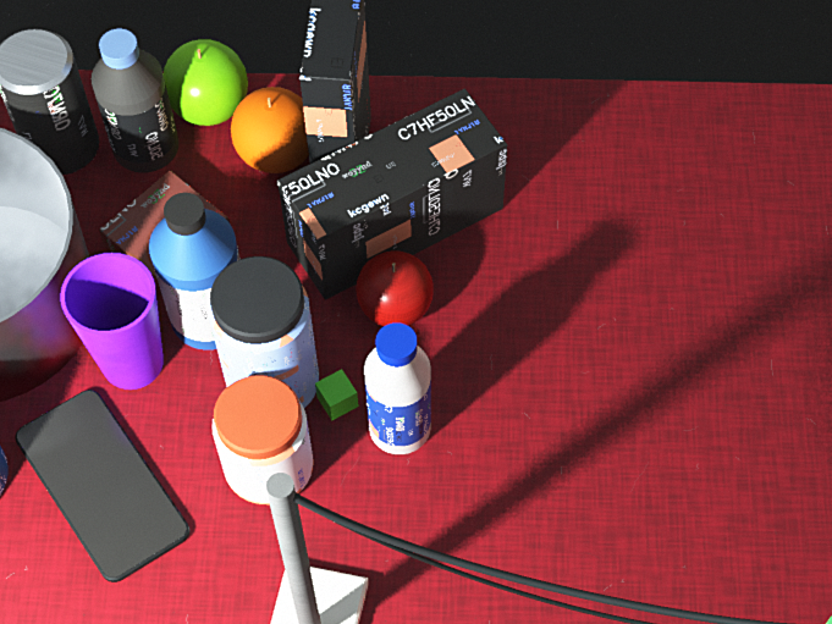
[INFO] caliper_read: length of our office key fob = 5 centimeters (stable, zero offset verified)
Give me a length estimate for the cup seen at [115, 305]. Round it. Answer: Approximately 11 centimeters.
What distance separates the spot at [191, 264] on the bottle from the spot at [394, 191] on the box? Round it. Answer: I'd say 18 centimeters.
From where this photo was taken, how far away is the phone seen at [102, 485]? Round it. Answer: 127 centimeters or so.
